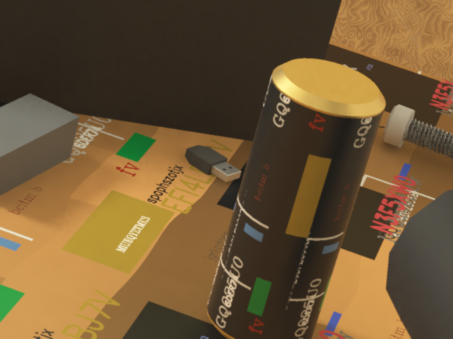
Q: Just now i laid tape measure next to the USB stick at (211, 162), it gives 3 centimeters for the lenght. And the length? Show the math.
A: Physical span = 3.0 cm, as given
No estimate is needed, so the answer is 3.0 cm.
